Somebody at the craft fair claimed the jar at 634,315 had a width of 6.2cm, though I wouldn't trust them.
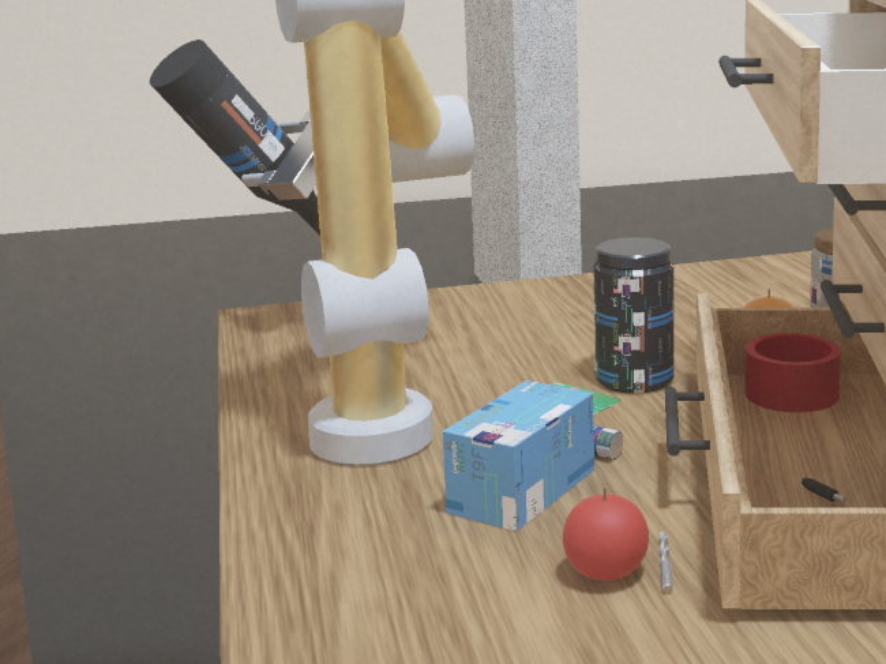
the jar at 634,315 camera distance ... 127.3cm
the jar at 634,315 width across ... 7.9cm
